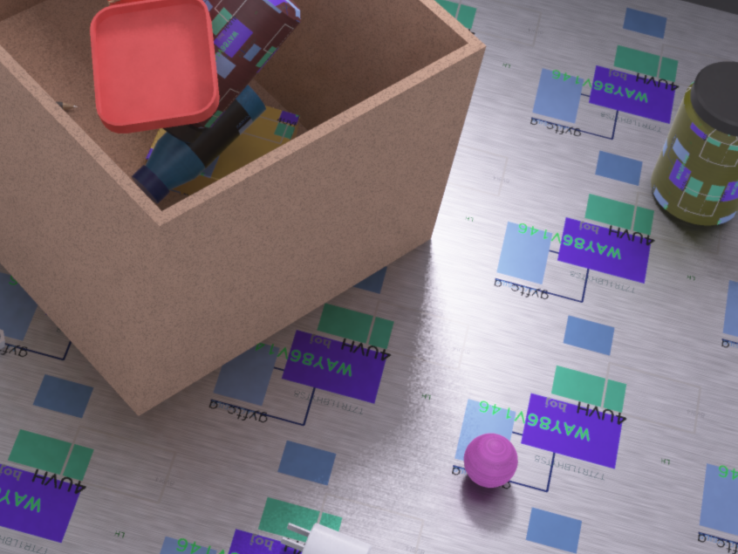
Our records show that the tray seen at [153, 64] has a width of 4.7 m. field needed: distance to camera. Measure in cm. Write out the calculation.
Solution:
4.7 m can't be right, so I'll go by the picture.
Actual span ≈ 9.0 cm
Edge pixels: (94, 70), (215, 57)
Span in the image = √((215 - 94)² + (70 - 57)²) = 122 px
Focal length ≈ 1920 px
Distance = focal length · actual span / span in the image = 1920 · 9.0 / 122 = 141.6 cm
